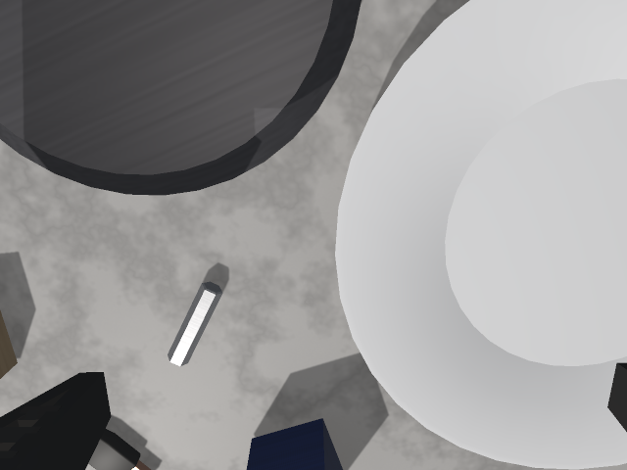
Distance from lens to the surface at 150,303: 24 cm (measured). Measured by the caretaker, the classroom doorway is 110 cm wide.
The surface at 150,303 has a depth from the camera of 24 cm.
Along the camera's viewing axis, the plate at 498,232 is 23 cm out.
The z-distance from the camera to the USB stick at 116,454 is 26 cm.
